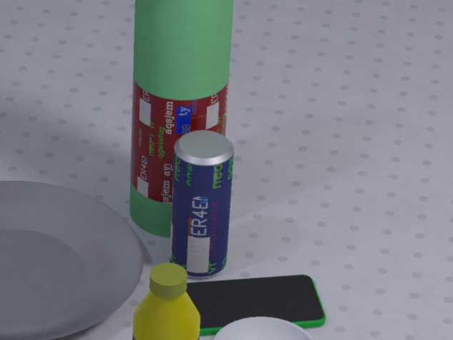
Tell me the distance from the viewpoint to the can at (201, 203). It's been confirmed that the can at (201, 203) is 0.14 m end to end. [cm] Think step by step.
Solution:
Physical span ≈ 14.0 cm (from the question)
Endpoints: (196, 278), (205, 130)
Span in the image = √((205 − 196)² + (278 − 130)²) = 148 px
Focal length ≈ 1900 px
Distance = focal length × physical span ÷ span in the image = 1900 × 14.0 ÷ 148 = 179.7 cm
